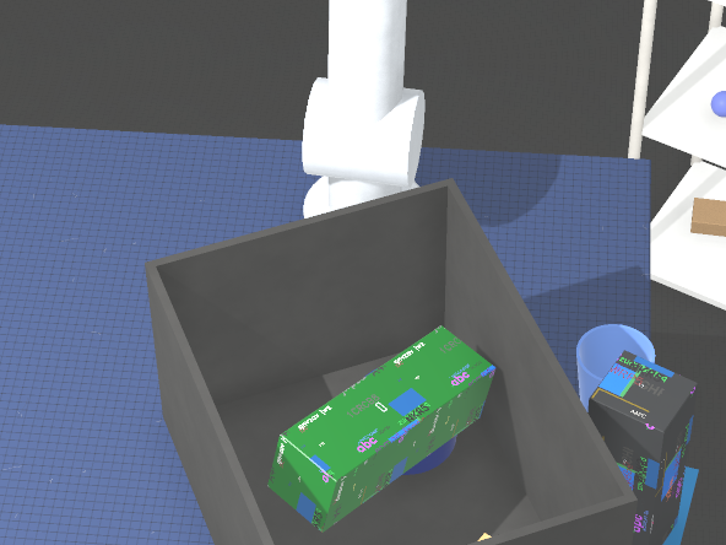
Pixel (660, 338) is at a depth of 3.5 m.
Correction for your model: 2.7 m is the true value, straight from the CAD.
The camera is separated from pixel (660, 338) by 2.7 m.
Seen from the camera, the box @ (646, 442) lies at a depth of 1.5 m.
